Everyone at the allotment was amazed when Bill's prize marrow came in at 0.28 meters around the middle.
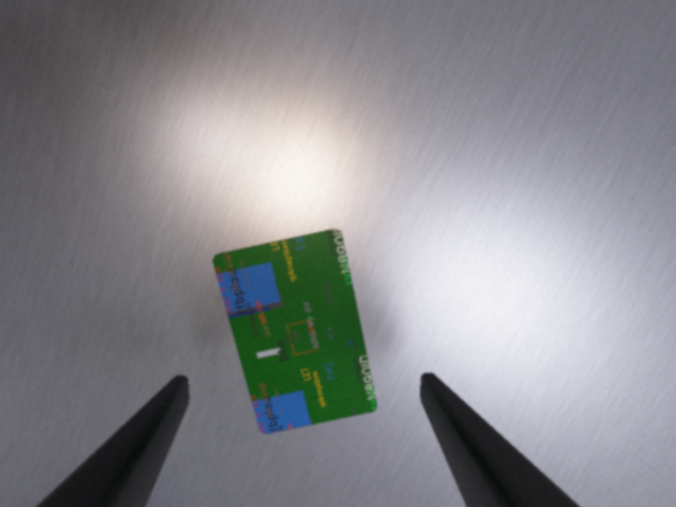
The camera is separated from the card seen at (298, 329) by 0.17 meters.
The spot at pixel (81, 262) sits 0.15 meters from the camera.
